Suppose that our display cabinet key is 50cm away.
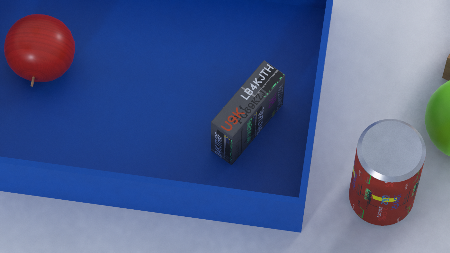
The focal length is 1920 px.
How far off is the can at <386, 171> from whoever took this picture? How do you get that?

Real size ≈ 6.5 cm
Opposite edges: (354, 163), (419, 180)
Size in the image = √((419 - 354)² + (180 - 163)²) = 67 px
Depth = focal length · real size / size in the image = 1920 · 6.5 / 67 = 186.3 cm
